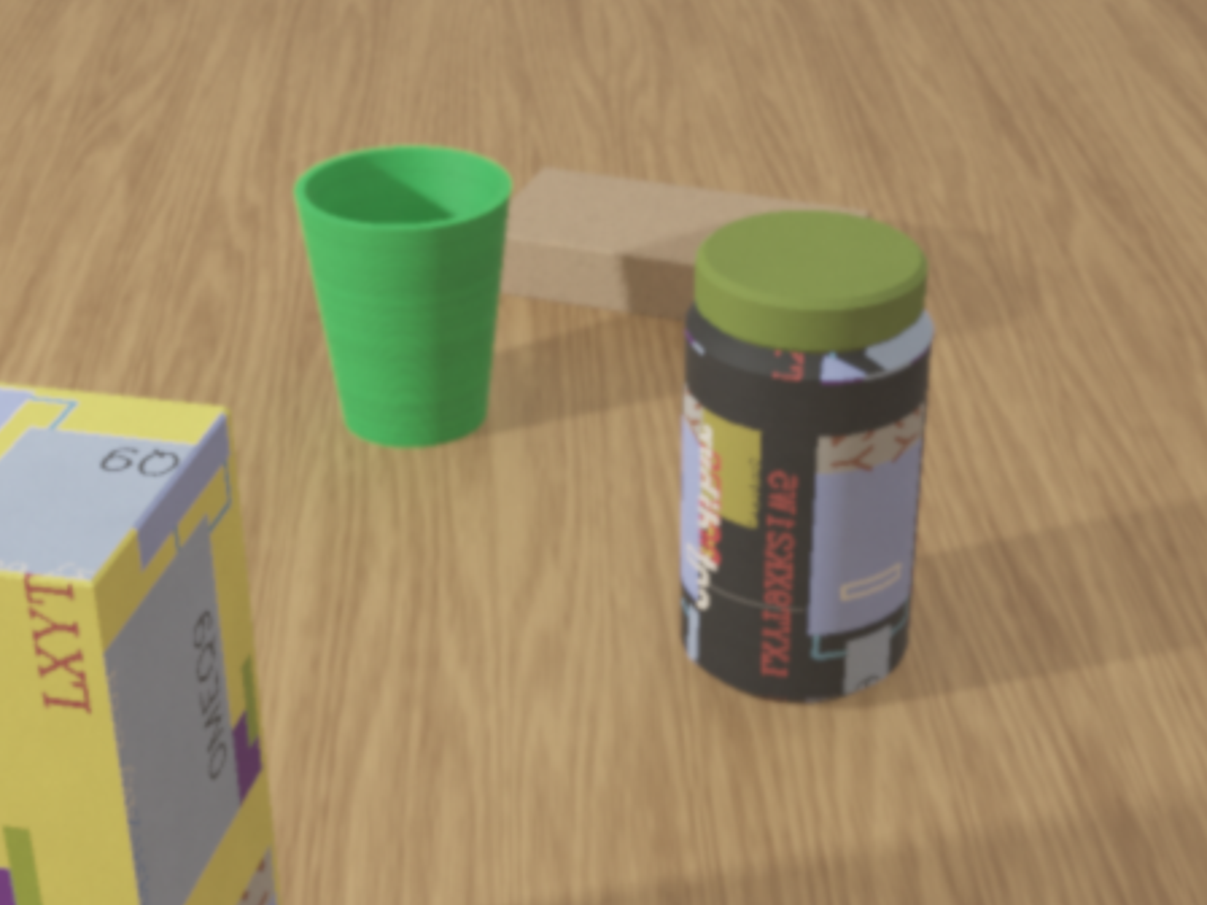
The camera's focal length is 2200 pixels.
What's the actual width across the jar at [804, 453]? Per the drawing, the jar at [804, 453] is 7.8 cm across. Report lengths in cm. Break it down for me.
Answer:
True size = 7.8 cm (your figure)
There's nothing to calculate: the width is 7.8 cm.
